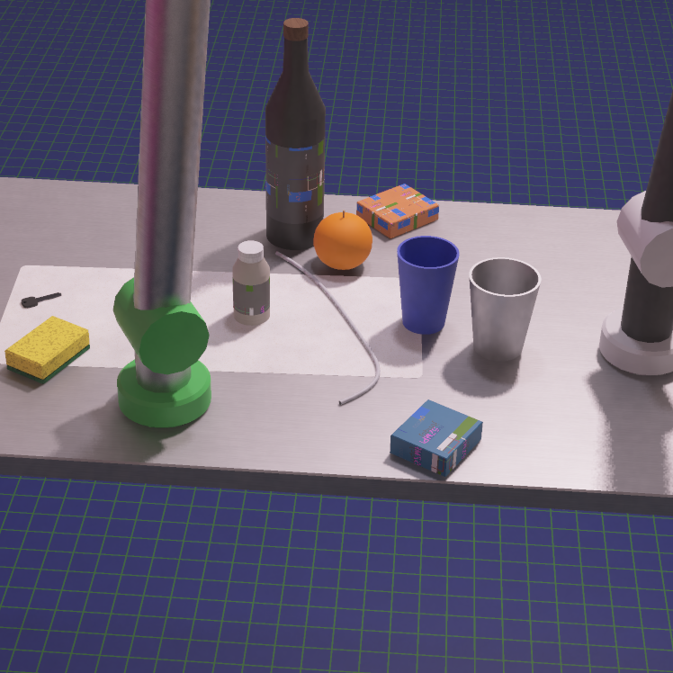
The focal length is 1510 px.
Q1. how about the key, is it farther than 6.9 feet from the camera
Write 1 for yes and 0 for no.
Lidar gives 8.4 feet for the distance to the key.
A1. 1

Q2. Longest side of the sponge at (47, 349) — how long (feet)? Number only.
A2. 0.4

